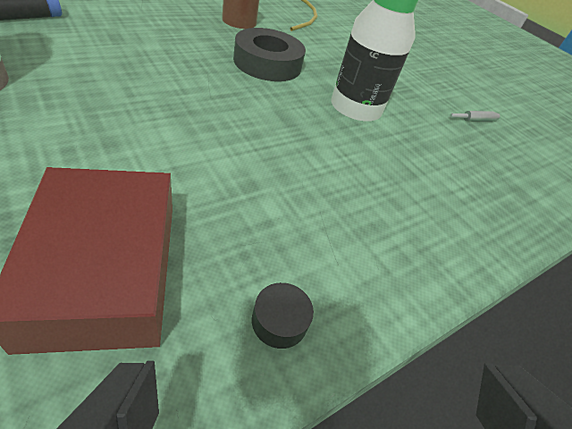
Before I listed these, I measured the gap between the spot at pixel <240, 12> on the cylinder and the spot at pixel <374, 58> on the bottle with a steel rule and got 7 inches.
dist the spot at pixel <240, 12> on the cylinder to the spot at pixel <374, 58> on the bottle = 7 inches
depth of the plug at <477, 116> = 13.5 inches
